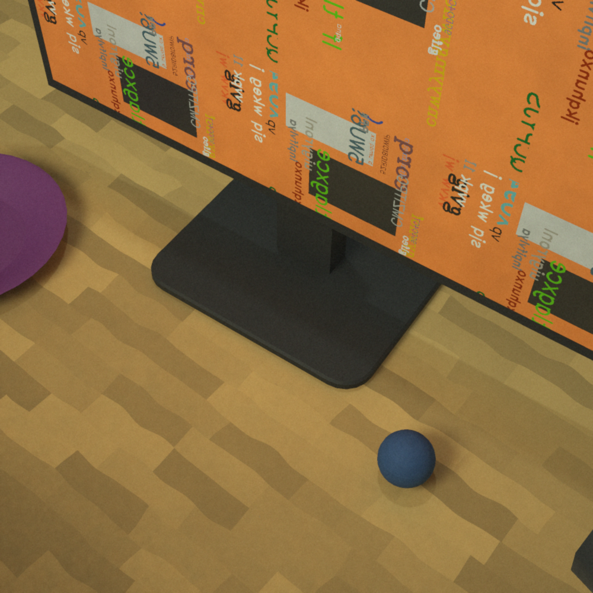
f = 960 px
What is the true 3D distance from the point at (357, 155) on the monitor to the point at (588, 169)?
about 17.4 centimetres

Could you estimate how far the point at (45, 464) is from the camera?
about 72.5 centimetres

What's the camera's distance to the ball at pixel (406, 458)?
about 68.6 centimetres

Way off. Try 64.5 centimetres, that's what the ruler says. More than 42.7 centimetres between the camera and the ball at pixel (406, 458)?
yep

